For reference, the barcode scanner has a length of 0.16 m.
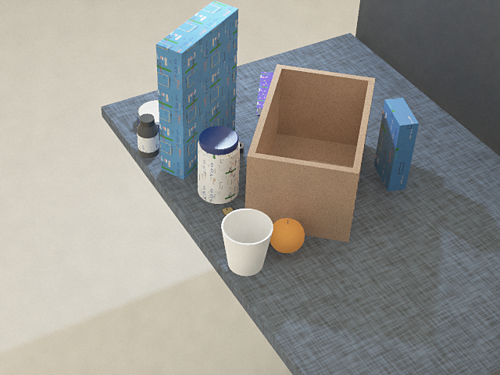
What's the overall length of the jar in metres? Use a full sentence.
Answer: The true length of the jar, not its pixel size, is 0.15 m.
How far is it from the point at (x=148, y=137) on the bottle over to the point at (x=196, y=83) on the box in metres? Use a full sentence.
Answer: The Euclidean distance from the point at (x=148, y=137) on the bottle to the point at (x=196, y=83) on the box measures 0.18 m.
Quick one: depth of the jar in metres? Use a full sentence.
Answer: Relative to the camera, the jar sits at a depth of 1.63 m.
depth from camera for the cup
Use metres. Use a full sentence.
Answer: Relative to the camera, the cup sits at a depth of 1.59 m.
